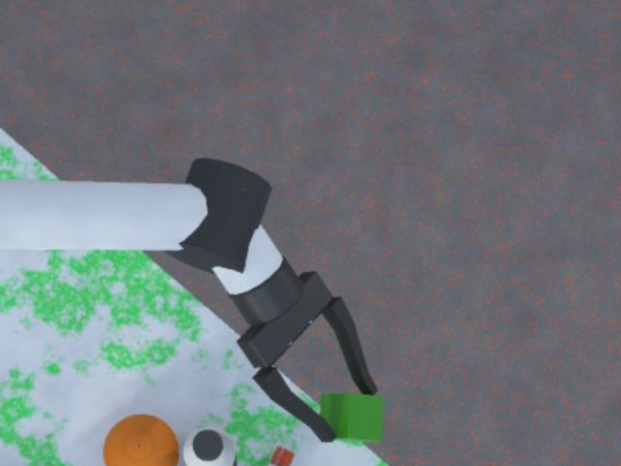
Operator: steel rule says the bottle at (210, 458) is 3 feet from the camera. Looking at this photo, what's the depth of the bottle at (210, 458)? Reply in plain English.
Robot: It's 3 feet, as stated.
